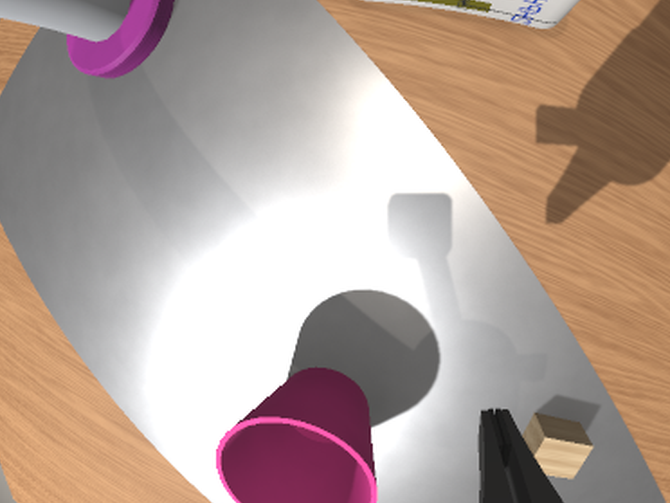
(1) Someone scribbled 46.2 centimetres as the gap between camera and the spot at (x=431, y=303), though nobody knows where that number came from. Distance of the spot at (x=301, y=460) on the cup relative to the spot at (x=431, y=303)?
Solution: Approximately 13.4 centimetres.
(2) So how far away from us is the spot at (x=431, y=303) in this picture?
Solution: Approximately 22.7 centimetres.
